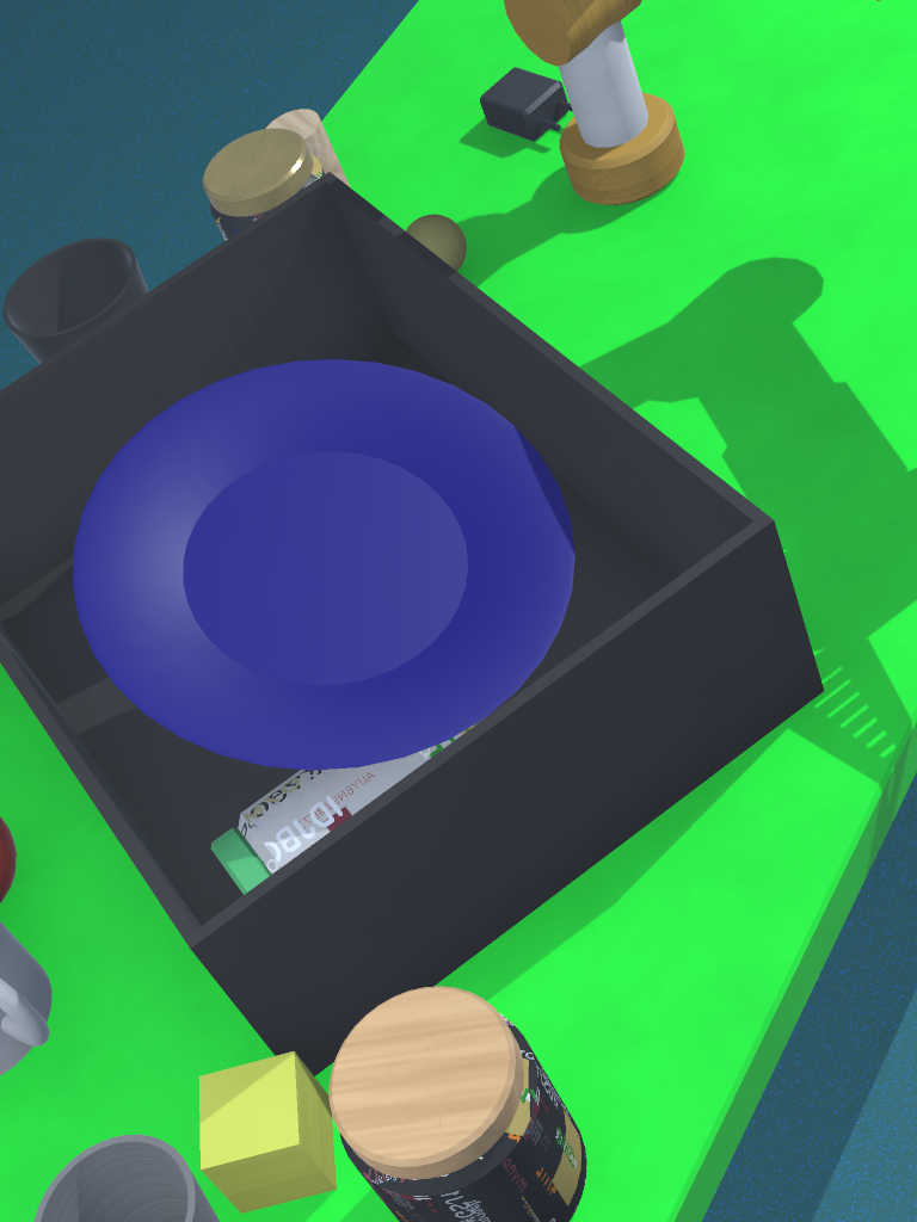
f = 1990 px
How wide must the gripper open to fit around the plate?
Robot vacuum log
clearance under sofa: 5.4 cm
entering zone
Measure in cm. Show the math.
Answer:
Depth ≈ 92.1 cm
Opposite edges: (72, 580), (573, 549)
Size in the image = √((573 − 72)² + (580 − 549)²) = 502 px
Real size = depth × size in the image / focal length = 92.1 × 502 / 1990 = 23.2 cm
